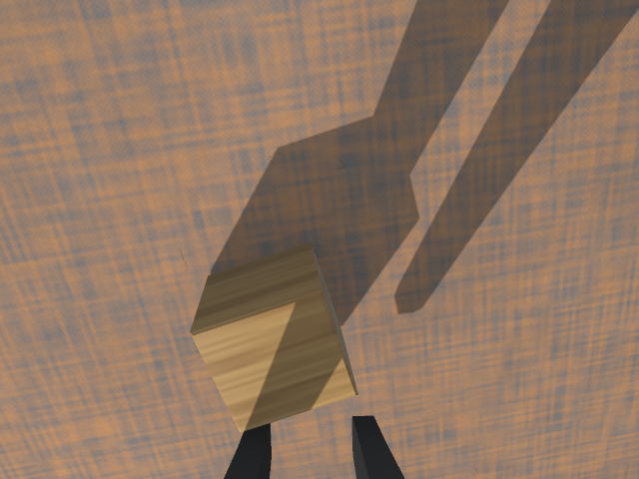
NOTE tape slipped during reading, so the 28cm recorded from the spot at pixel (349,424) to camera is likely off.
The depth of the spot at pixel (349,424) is 14cm.
